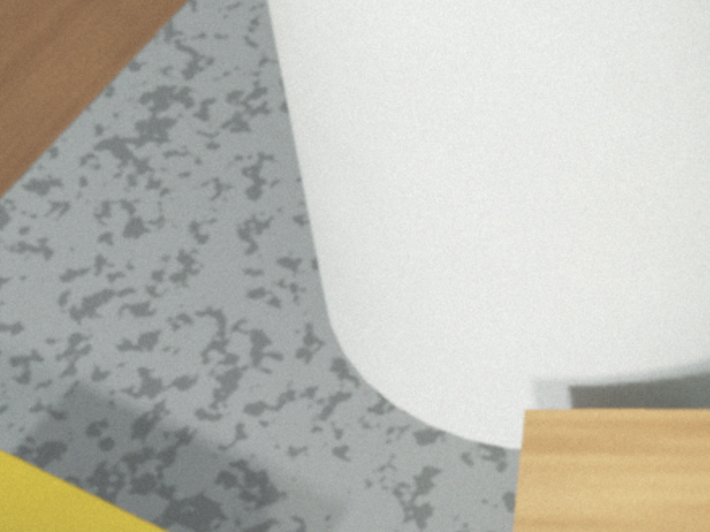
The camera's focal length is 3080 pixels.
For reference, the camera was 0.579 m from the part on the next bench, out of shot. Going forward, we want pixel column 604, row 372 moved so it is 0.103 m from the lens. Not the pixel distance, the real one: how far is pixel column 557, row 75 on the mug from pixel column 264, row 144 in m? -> 0.11
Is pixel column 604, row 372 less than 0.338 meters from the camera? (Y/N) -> N
